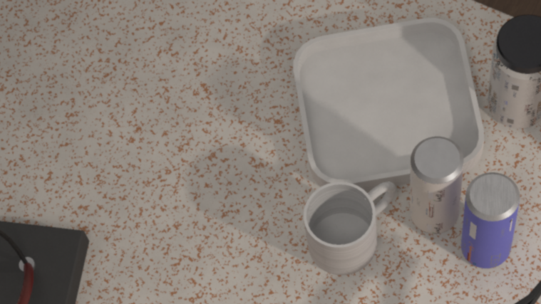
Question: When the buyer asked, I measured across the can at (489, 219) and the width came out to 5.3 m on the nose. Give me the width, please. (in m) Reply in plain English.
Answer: Roughly 0.05 m. The 5.3 m figure must have the wrong number or unit.

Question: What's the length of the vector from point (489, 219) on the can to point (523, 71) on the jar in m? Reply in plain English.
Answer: Around 0.17 m.

